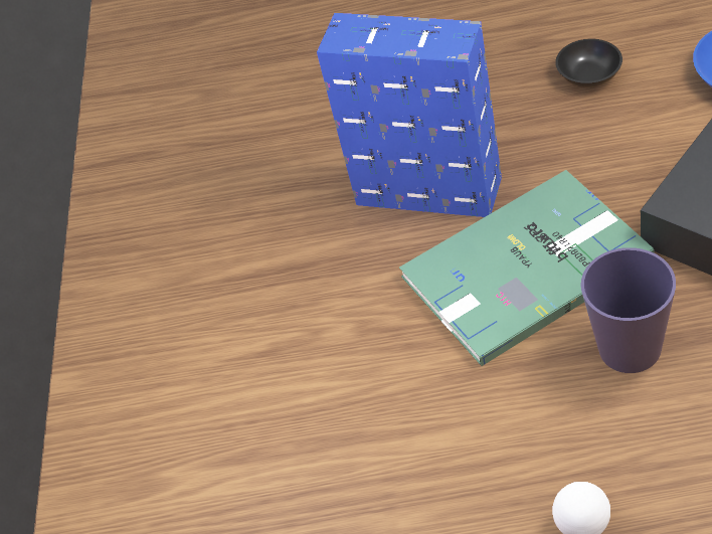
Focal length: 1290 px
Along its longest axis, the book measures 0.22 m.
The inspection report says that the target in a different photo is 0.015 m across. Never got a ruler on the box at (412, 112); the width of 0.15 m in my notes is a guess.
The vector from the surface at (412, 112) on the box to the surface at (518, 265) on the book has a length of 0.19 m.
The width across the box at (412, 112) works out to 0.16 m.
